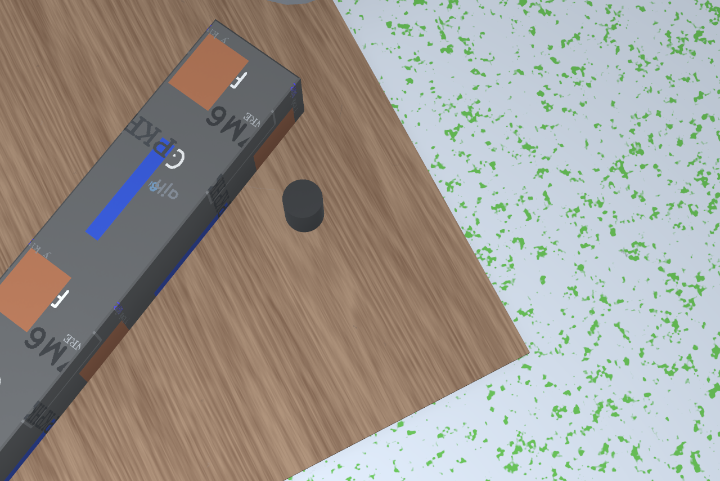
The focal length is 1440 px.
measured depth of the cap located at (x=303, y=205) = 59.2 centimetres
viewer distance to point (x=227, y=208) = 61.5 centimetres
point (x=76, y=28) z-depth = 63.7 centimetres
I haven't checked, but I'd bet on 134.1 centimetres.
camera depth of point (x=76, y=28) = 63.7 centimetres
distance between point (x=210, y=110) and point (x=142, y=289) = 7.7 centimetres
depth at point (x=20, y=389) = 55.4 centimetres
